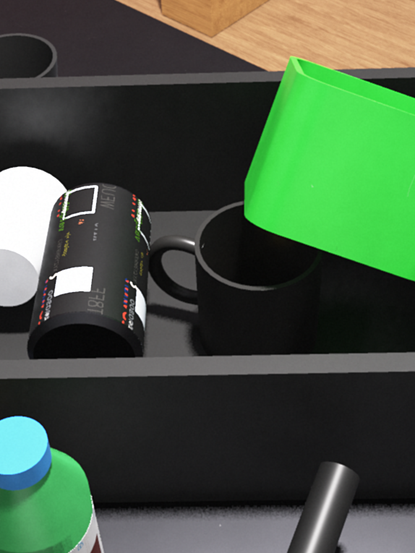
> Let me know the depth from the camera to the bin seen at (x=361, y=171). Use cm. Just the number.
52
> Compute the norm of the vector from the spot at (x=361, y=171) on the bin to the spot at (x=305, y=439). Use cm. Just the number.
15
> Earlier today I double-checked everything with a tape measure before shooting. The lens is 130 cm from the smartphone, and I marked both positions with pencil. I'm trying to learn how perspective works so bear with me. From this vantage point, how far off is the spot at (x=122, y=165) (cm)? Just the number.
70
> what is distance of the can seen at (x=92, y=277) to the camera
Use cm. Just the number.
55
